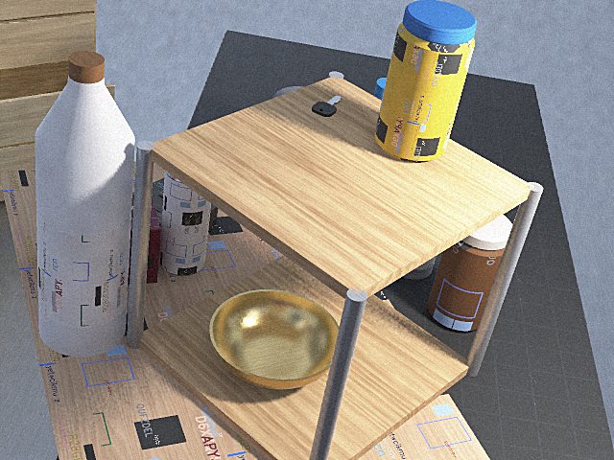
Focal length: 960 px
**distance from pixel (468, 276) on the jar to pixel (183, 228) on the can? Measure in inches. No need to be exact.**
12 inches

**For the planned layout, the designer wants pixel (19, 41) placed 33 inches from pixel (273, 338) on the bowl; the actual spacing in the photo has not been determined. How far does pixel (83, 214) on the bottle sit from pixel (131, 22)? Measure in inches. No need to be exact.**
112 inches

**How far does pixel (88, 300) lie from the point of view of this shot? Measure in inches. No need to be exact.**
36 inches

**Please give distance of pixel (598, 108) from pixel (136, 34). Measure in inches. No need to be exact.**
68 inches

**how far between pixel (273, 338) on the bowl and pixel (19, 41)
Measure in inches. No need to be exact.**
62 inches

